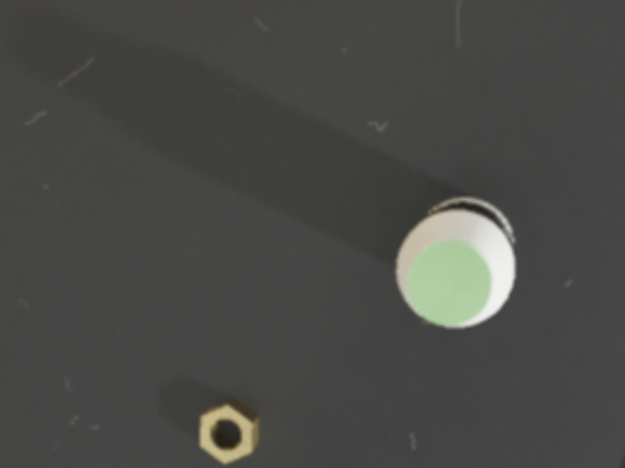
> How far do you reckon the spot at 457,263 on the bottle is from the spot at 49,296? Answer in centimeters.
23.7 centimetres
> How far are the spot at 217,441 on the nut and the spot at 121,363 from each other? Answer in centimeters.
6.4 centimetres
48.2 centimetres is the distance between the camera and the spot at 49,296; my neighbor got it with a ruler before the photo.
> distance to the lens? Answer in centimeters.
48.2 centimetres
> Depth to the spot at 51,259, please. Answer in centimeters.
47.9 centimetres
